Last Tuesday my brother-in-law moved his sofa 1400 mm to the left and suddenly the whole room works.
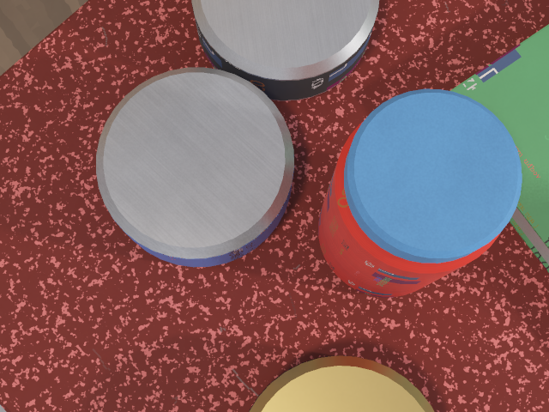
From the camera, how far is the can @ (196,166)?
325 mm
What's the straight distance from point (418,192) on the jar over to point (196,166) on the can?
114 mm
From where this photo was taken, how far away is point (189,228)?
319 mm
